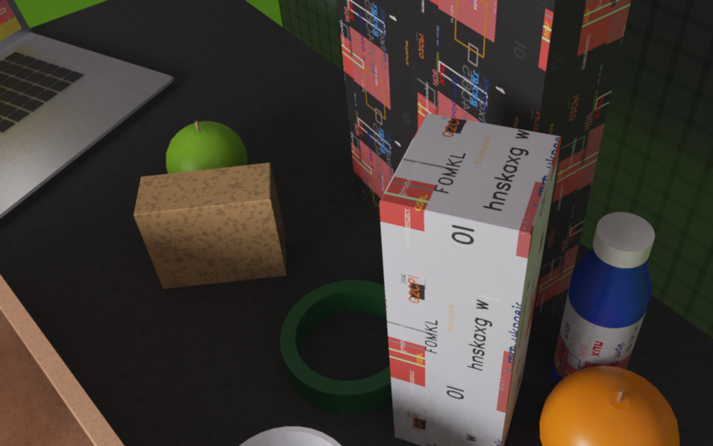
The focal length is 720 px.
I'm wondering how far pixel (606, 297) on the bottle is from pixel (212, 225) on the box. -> 27.7 centimeters
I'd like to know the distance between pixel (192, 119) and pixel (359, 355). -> 33.8 centimeters
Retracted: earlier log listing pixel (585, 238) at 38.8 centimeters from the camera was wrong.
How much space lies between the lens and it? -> 75.5 centimeters
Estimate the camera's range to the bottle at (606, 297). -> 40.2 centimeters
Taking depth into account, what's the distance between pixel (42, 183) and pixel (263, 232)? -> 25.3 centimeters
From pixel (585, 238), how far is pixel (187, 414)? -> 45.7 centimeters
